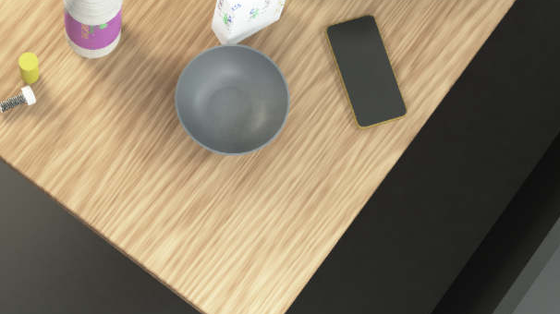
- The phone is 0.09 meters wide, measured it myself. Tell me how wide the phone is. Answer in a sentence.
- The width of the phone is 0.09 meters.
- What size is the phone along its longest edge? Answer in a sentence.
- The span of the phone along its longest direction is 0.18 meters.
